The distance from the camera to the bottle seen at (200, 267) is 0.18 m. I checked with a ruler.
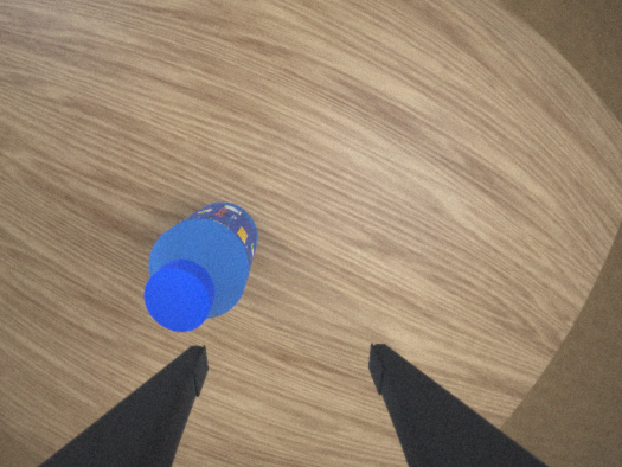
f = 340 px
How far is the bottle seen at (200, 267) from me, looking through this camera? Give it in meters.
0.18
